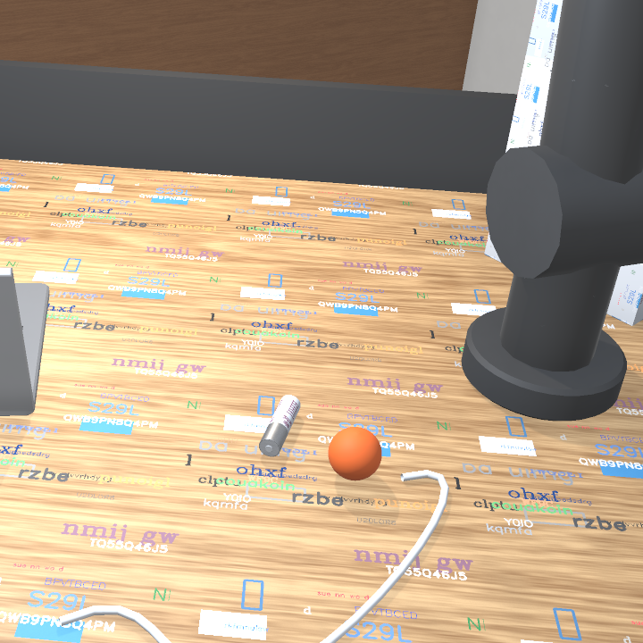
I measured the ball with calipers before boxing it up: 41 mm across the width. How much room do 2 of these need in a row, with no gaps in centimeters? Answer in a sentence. Going by the figure you gave, it's 8.2 cm.
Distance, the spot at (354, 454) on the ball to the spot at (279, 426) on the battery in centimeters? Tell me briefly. Straight line: 7.7 cm.
